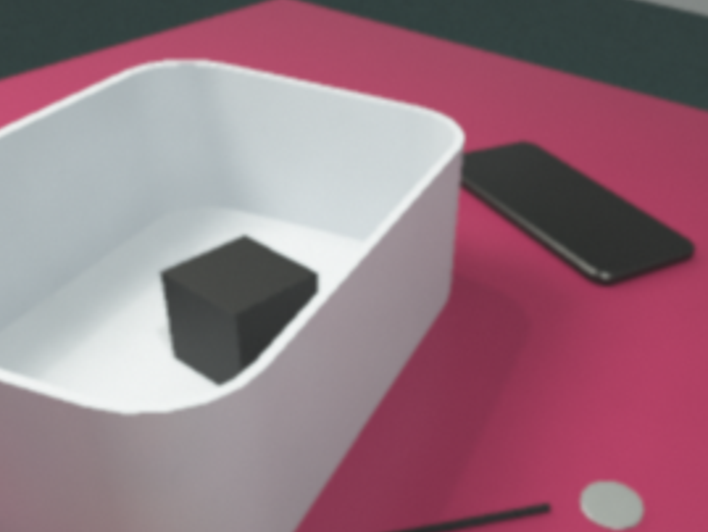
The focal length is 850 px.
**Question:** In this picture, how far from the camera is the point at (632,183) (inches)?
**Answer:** around 21.2in

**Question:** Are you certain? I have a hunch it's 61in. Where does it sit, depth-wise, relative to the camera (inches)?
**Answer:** around 21.2in

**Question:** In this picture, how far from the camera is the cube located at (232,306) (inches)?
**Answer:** around 12.9in

